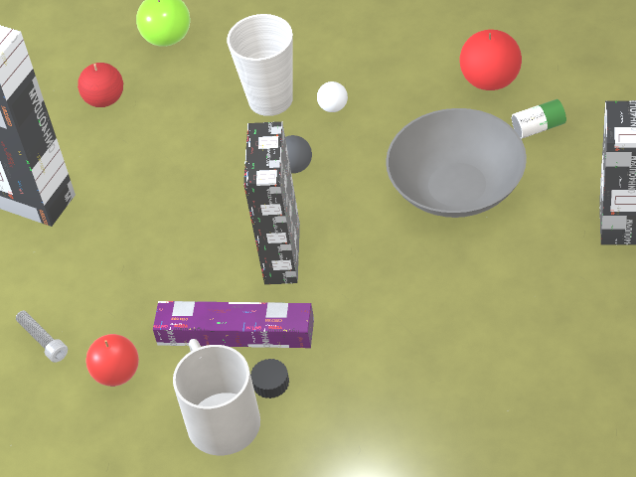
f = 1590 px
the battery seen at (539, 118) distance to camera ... 2 m
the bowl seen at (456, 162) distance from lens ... 2 m
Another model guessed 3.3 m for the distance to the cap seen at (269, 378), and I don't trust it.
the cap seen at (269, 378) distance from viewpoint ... 1.81 m
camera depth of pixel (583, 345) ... 1.81 m
